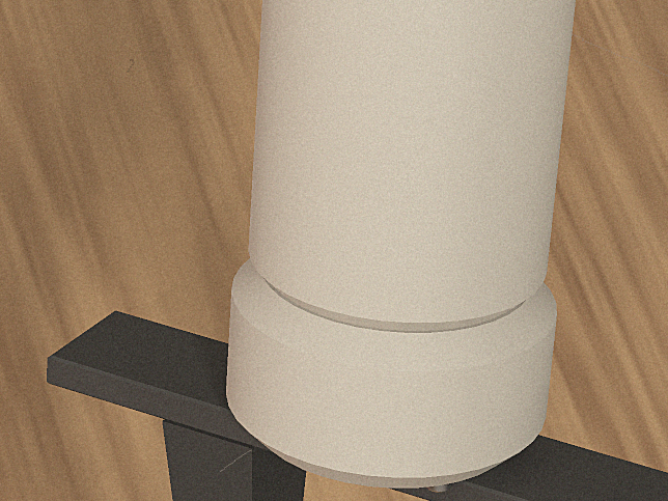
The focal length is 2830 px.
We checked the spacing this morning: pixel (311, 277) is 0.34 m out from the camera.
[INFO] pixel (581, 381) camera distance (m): 0.655
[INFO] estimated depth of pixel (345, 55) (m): 0.327
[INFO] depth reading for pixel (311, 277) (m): 0.34
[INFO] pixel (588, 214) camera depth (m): 0.678
